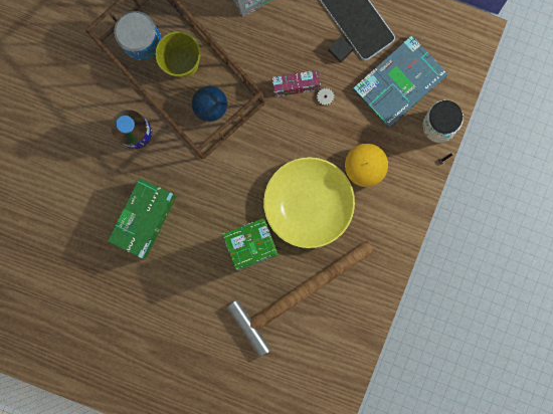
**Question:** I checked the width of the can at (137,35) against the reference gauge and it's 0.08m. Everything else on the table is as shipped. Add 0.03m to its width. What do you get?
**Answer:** 0.11m.

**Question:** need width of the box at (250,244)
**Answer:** 0.09m.

